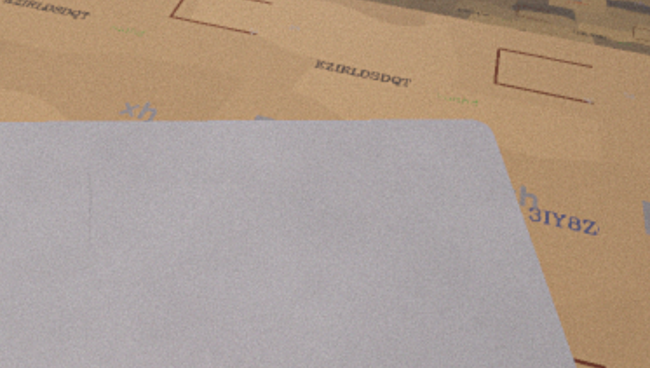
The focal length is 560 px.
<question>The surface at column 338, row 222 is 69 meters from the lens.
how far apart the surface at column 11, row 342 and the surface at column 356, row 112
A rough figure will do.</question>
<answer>0.19 meters</answer>
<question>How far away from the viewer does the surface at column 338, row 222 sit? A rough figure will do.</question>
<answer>Roughly 0.24 meters. The 69 meters figure must have the wrong number or unit.</answer>
